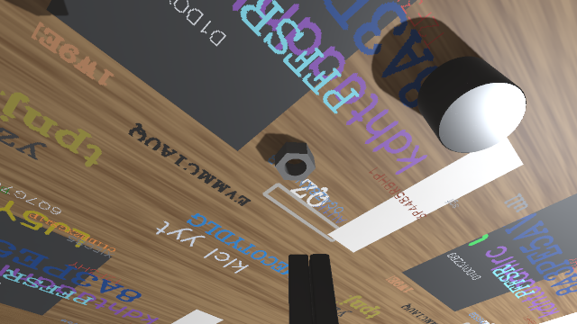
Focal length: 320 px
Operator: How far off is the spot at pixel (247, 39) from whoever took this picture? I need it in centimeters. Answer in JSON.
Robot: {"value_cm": 18}
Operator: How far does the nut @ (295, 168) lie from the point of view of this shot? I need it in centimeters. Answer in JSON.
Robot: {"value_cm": 24}
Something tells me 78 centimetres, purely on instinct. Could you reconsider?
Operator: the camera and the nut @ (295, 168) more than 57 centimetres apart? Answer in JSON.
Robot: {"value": false}
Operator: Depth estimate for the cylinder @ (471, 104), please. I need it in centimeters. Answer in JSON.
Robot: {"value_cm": 18}
